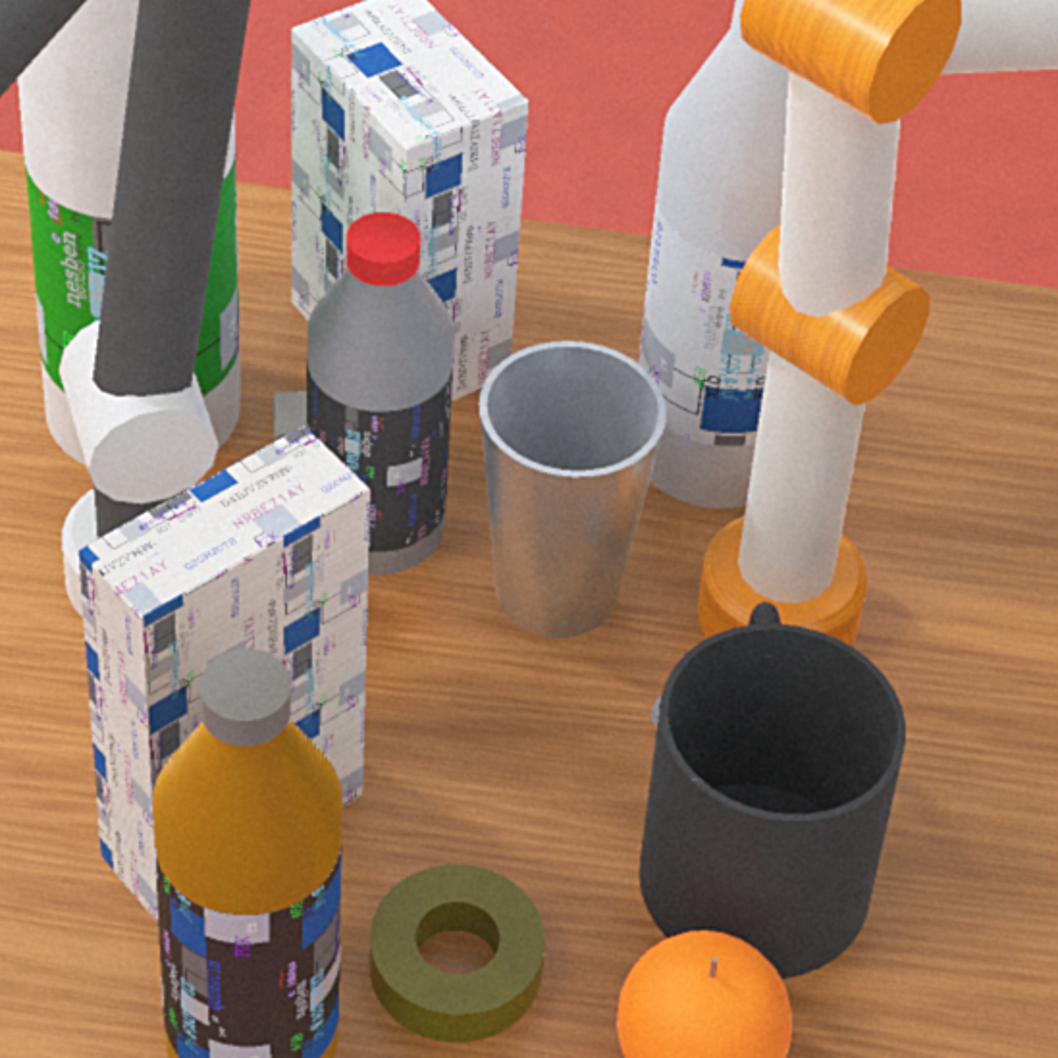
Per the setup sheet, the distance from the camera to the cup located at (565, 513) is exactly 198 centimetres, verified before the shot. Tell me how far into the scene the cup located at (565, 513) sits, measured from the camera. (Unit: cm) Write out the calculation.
Depth = 198.0 cm (from the question)
No estimate is needed, so the answer is 198.0 cm.
